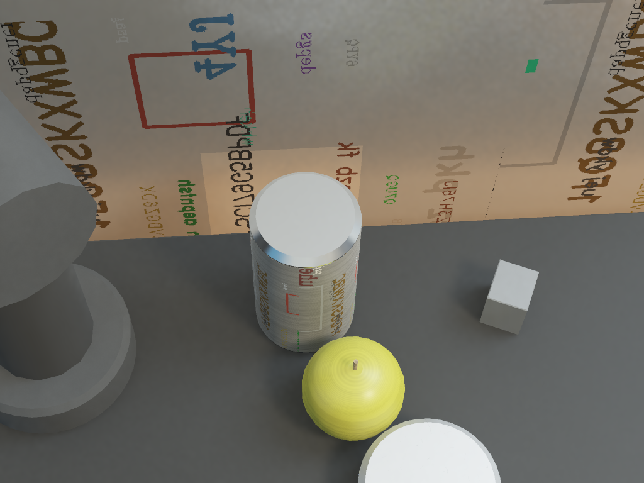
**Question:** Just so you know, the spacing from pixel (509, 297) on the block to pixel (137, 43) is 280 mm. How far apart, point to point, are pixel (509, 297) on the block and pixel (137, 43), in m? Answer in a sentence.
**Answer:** It's 0.28 m, as stated.

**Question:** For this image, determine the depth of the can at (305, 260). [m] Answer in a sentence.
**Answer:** The depth is 0.617 m.

